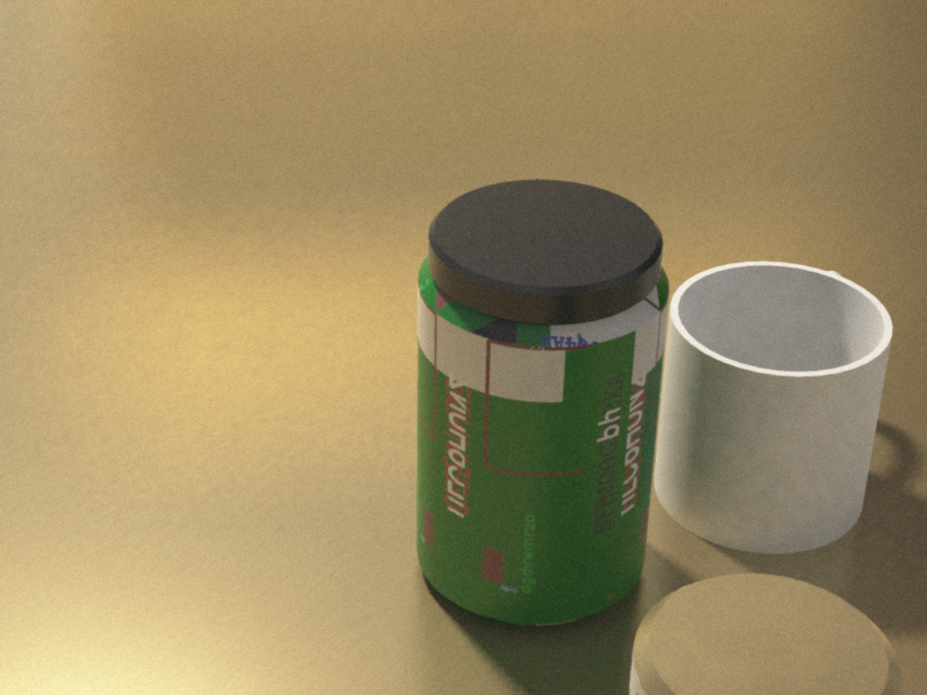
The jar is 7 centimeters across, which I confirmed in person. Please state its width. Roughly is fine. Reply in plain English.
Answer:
7 centimeters
